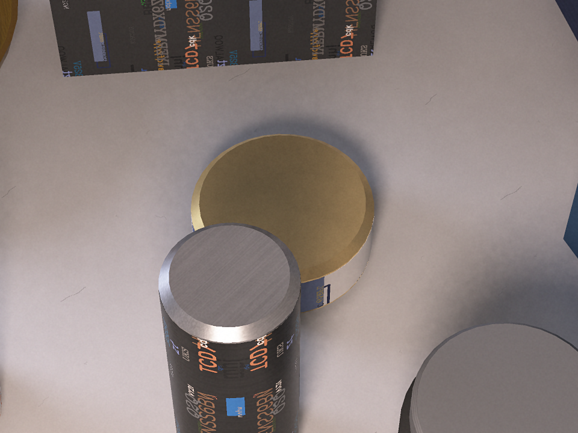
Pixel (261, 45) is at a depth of 80 cm.
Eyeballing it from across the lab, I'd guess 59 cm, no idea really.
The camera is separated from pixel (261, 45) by 80 cm.
